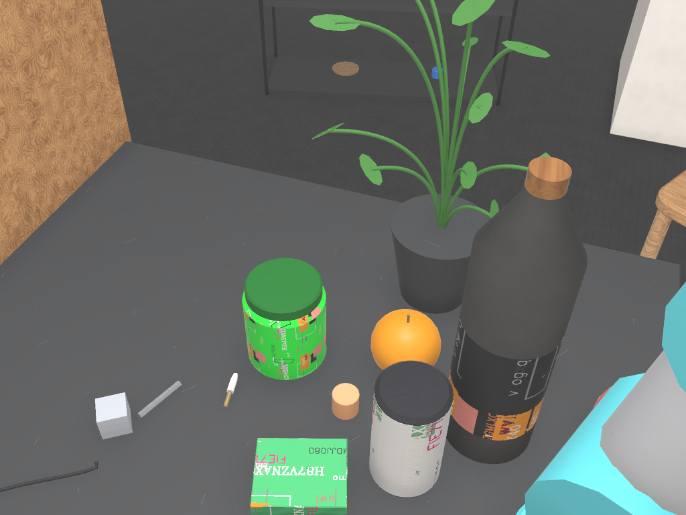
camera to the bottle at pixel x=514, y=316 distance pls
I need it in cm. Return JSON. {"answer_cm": 55}
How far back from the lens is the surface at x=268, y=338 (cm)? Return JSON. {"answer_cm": 71}
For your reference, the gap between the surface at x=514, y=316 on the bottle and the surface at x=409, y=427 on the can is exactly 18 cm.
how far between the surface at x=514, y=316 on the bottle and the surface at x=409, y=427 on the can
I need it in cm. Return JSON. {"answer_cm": 18}
